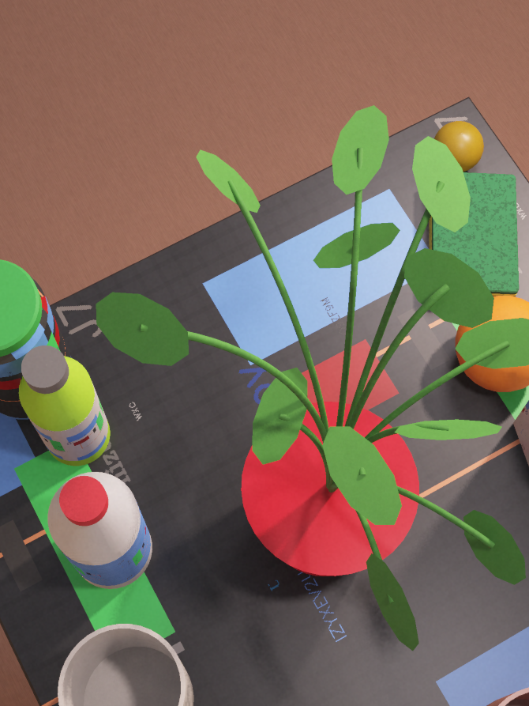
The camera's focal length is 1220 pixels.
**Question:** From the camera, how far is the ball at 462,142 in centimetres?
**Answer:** 101 centimetres

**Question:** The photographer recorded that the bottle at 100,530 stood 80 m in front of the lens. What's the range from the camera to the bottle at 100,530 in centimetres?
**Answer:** I think there's been a mix-up: it looks like 79.7 centimetres, not 80 m.

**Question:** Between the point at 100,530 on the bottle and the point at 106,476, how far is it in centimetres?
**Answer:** 4.5 centimetres

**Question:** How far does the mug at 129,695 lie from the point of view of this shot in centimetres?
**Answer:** 89.4 centimetres

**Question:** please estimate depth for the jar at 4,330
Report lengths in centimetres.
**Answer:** 83.1 centimetres

